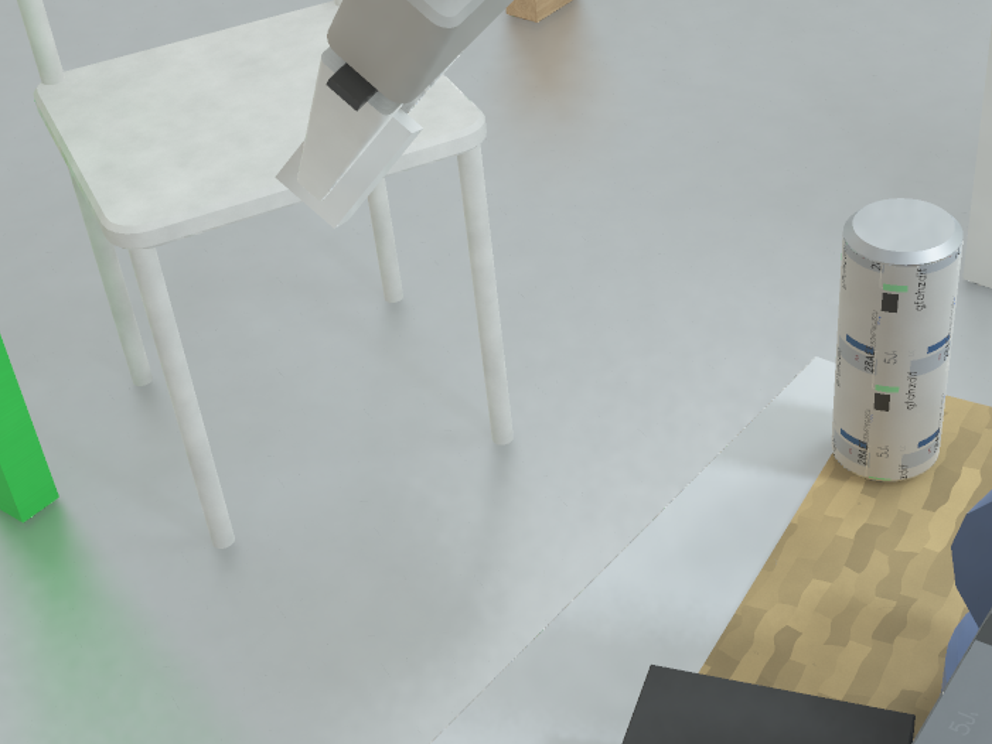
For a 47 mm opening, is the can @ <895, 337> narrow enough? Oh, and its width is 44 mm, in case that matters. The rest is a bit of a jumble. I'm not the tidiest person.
Yes
